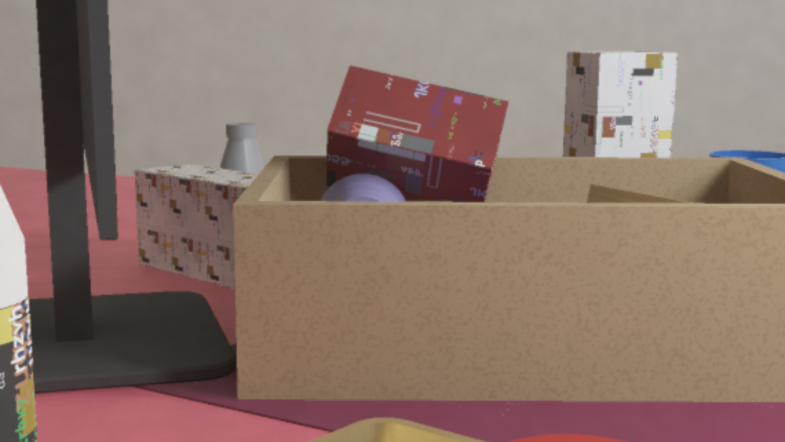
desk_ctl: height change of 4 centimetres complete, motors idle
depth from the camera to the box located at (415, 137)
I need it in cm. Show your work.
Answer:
Physical size ~ 12.3 cm
Edge pixels: (329, 123), (495, 161)
Apparent size = sqrt((495 - 329)**2 + (161 - 123)**2) = 170 px
Focal length ~ 1120 px
Depth = focal length * physical size / apparent size = 1120 * 12.3 / 170 = 81.0 cm
